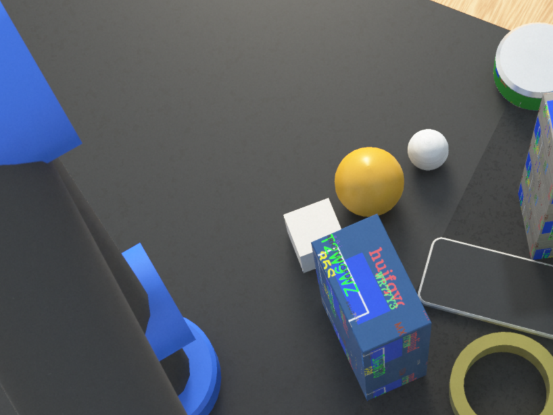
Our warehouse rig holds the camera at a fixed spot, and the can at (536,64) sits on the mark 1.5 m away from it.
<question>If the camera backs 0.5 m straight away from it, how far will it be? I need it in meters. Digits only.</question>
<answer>2</answer>
